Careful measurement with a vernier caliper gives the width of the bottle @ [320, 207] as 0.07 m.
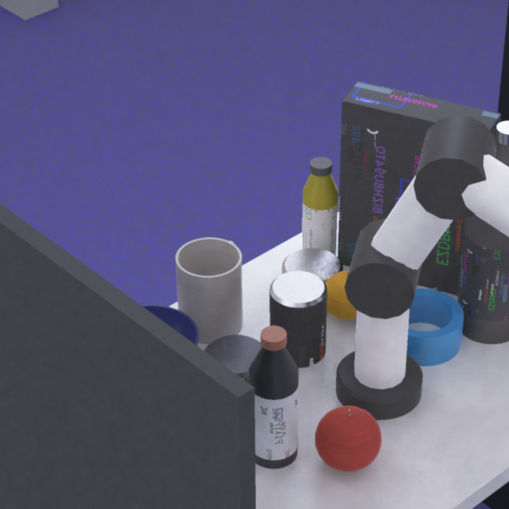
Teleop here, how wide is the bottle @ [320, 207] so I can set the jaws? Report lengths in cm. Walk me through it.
Actual size ~ 7.0 cm, as given
There's nothing to calculate: the width is 7.0 cm.
